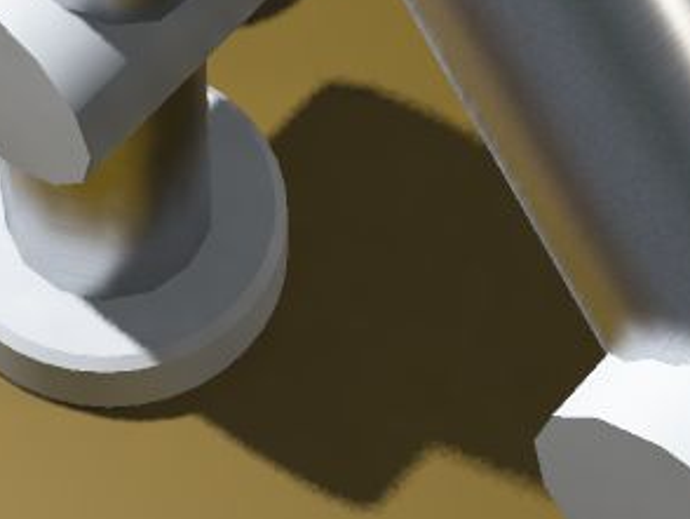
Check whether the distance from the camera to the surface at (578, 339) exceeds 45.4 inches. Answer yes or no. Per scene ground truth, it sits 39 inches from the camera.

No.

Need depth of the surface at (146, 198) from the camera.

36.3 inches.

